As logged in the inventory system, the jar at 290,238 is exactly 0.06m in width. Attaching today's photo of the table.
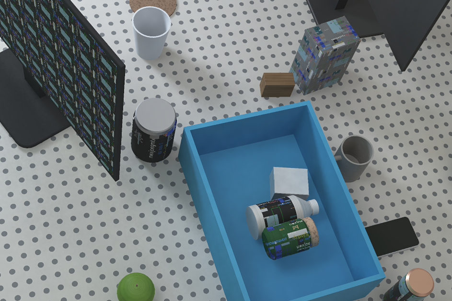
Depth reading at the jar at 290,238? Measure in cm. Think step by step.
Actual size = 6.0 cm (your figure)
Edges: (285, 222), (295, 253)
Size in pixels = sqrt((295 - 285)^2 + (253 - 222)^2) = 33 px
Focal length: about 750 px
Depth = focal length * actual size / size in pixels = 750 * 6.0 / 33 = 136.4 cm
